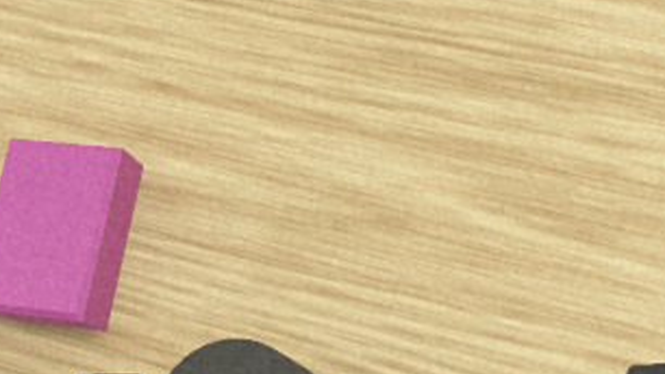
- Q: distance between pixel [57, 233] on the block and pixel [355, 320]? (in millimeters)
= 62
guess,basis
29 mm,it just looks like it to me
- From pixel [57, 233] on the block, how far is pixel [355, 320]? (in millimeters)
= 62
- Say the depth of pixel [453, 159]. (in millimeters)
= 196
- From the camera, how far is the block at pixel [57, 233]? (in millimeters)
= 193
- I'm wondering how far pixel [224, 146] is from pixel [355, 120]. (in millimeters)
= 29
